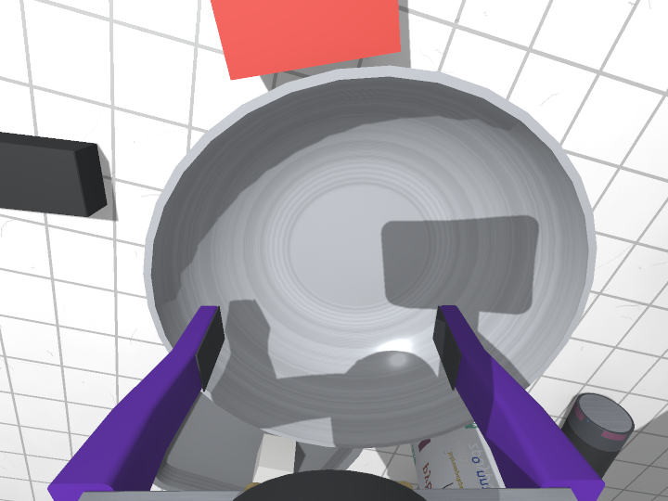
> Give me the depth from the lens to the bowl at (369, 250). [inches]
7.8 inches
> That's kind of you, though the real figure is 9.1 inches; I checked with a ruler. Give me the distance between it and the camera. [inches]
9.1 inches
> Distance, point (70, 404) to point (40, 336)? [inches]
2.9 inches
